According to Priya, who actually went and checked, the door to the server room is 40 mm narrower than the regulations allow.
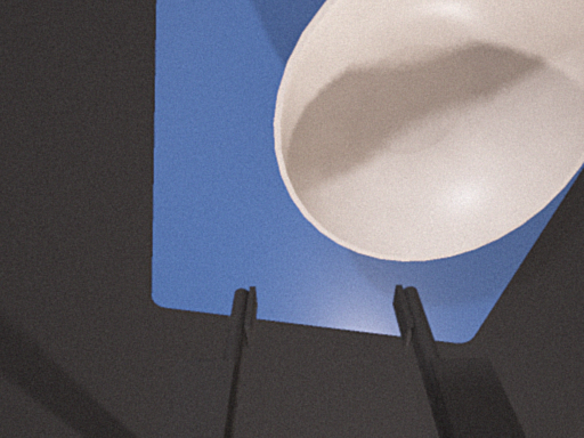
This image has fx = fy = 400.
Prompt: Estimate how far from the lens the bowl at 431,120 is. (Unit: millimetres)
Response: 241

